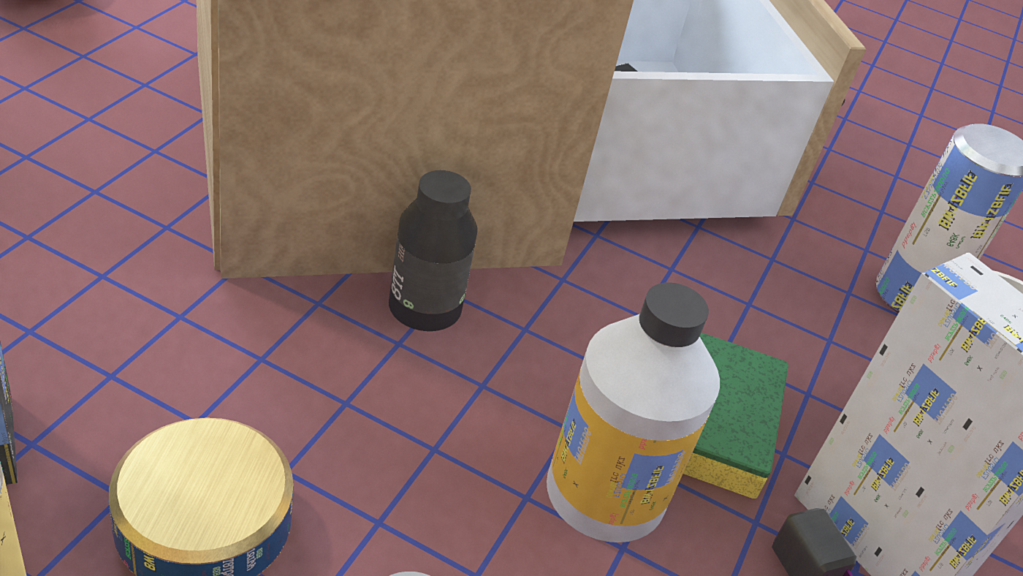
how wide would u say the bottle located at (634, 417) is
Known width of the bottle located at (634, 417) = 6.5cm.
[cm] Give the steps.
Real span = 6.5 cm (your figure)
No estimate is needed, so the answer is 6.5 cm.
